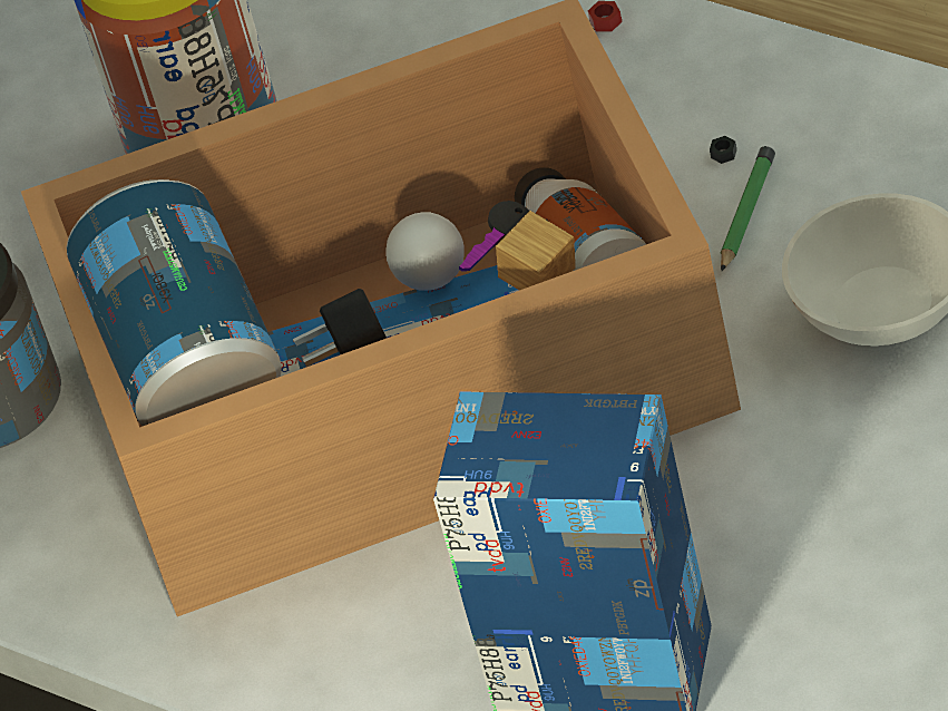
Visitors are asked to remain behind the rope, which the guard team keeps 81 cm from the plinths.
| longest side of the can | 12 cm. |
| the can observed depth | 204 cm. |
